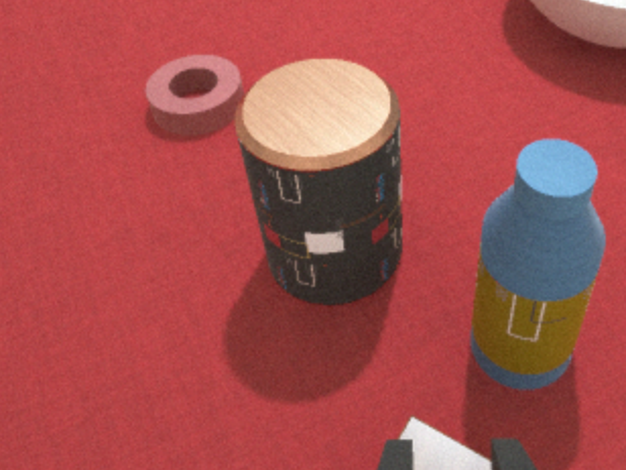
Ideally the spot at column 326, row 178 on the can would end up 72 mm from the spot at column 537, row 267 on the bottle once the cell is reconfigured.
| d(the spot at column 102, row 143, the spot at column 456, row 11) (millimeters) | 278 |
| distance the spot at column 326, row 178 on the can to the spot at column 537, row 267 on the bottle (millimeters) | 94 |
